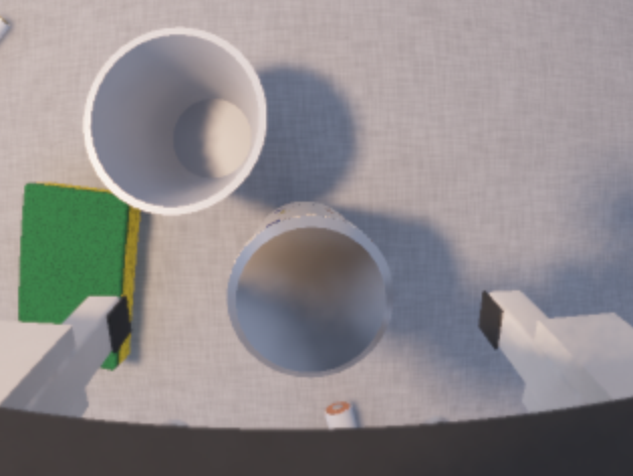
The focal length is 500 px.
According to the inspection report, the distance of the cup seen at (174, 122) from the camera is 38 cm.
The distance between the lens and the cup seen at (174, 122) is 38 cm.
